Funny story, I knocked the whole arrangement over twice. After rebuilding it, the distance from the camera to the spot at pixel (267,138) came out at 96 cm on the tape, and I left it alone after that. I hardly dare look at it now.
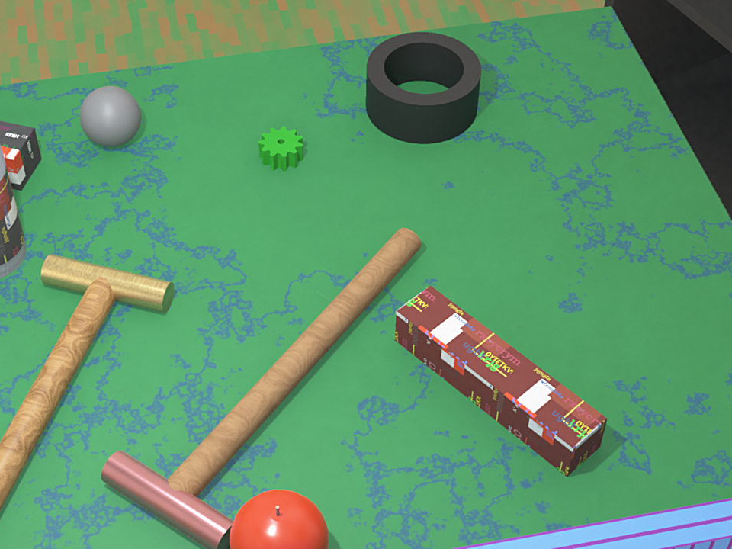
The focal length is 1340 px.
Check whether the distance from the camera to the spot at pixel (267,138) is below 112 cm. Yes
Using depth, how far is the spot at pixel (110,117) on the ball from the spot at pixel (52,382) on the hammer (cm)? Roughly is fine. 22 cm
